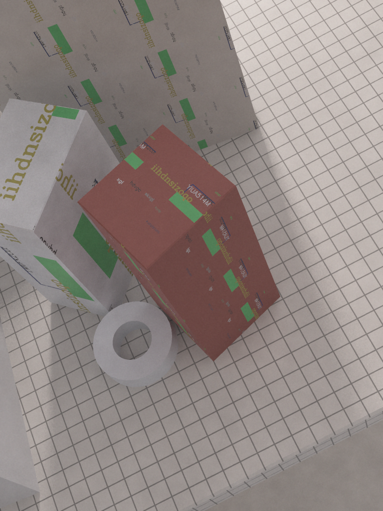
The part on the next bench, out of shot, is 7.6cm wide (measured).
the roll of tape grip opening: 6.7cm
